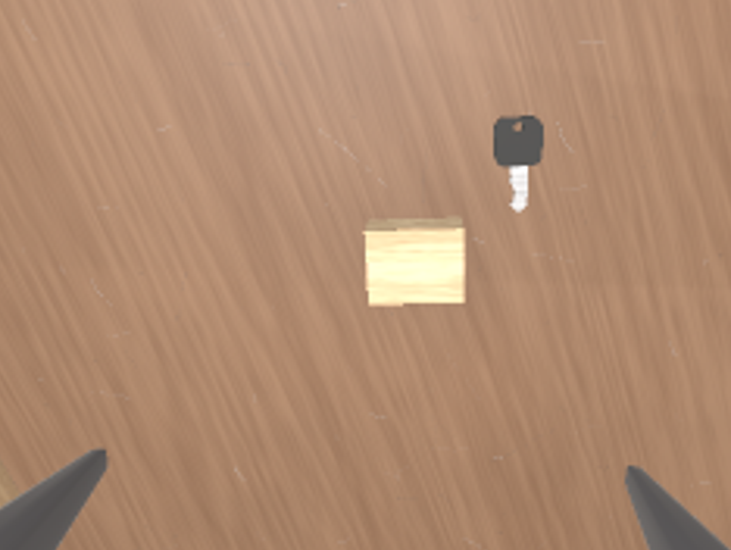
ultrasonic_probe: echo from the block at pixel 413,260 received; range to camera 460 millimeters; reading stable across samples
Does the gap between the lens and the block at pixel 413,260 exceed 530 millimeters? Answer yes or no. No
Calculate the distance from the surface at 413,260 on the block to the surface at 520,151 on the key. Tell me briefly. 92 millimeters
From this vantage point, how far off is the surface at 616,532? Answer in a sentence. The depth is 538 millimeters.
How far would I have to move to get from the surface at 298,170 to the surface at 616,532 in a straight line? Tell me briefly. Straight line: 344 millimeters.
